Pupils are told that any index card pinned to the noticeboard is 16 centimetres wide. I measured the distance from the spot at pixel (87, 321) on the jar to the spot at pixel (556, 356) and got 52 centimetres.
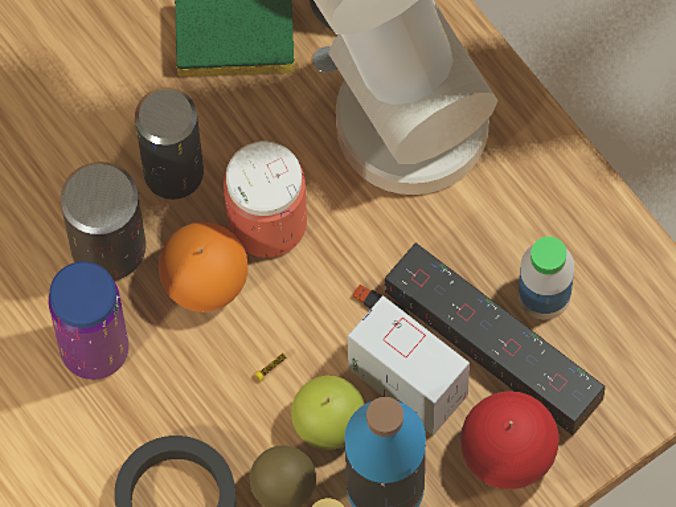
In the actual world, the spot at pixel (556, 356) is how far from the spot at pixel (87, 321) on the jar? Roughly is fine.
52 centimetres
